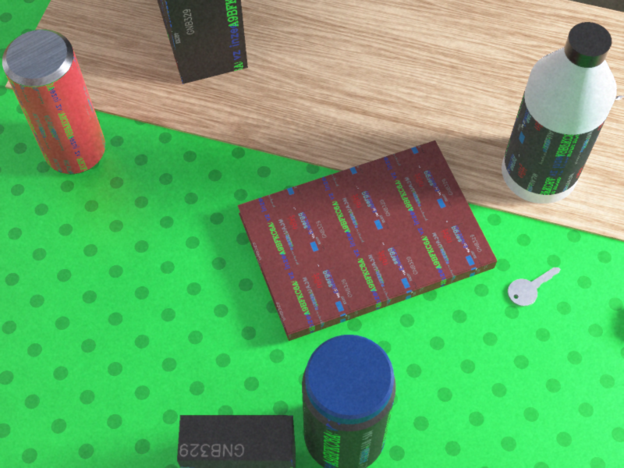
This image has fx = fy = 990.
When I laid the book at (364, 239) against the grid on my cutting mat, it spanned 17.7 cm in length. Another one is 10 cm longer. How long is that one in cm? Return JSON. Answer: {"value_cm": 27.7}
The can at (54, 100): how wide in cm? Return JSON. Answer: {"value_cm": 5.2}
